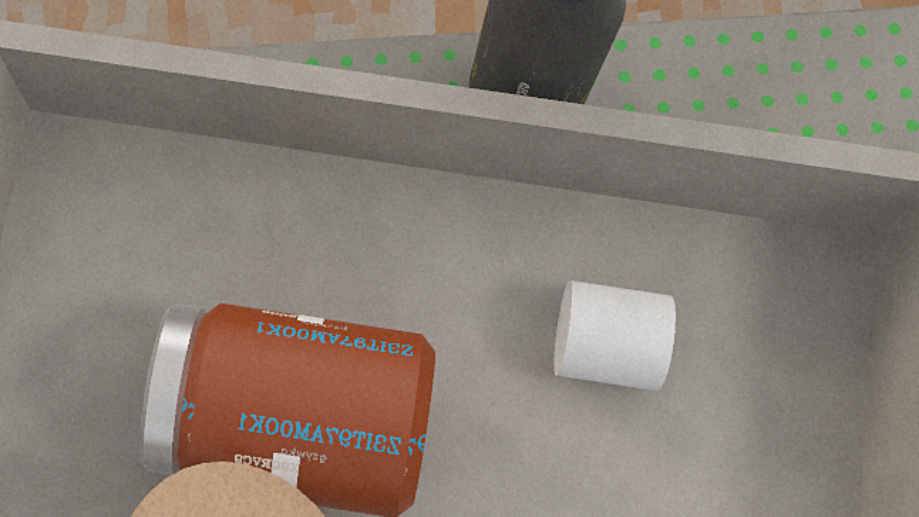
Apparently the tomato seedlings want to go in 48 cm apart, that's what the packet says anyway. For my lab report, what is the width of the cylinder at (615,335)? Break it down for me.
Distance ≈ 58.4 cm
Edges: (558, 327), (672, 344)
Size in pixels = √((672 − 558)² + (344 − 327)²) = 115 px
Focal length ≈ 1460 px
Physical size = distance × size in pixels ÷ focal length = 58.4 × 115 ÷ 1460 = 4.6 cm
